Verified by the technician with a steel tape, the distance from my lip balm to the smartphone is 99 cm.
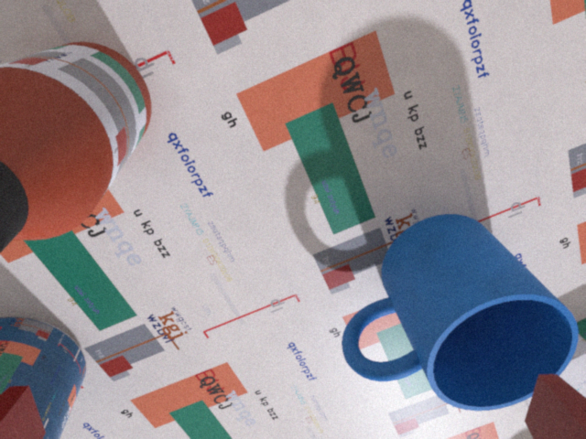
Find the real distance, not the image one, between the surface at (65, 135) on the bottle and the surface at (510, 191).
23.8 cm
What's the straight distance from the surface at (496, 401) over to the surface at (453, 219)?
9.9 cm
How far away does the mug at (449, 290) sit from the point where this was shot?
21.6 cm
